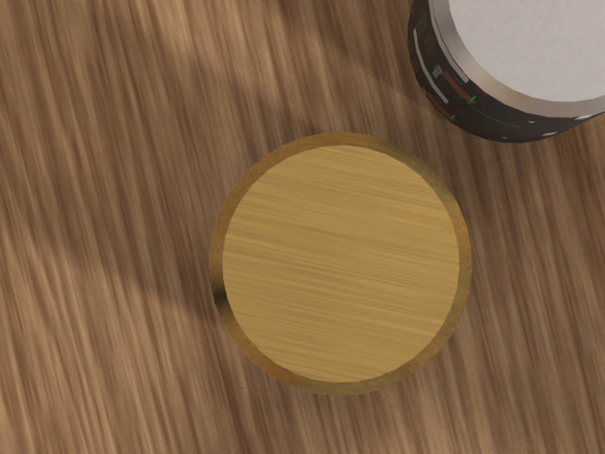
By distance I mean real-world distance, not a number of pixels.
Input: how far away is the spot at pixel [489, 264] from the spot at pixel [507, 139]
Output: The 3D distance between the spot at pixel [507, 139] and the spot at pixel [489, 264] comes to 47 millimetres.
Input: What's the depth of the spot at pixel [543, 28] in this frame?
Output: The camera is separated from the spot at pixel [543, 28] by 436 millimetres.
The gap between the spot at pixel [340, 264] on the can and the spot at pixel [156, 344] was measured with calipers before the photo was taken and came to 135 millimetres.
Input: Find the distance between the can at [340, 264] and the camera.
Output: Along the camera's viewing axis, the can at [340, 264] is 454 millimetres out.
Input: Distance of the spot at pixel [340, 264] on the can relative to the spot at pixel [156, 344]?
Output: As the crow flies, the spot at pixel [340, 264] on the can to the spot at pixel [156, 344] is 135 millimetres.
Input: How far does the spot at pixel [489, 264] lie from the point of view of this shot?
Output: The spot at pixel [489, 264] is at a depth of 568 millimetres.
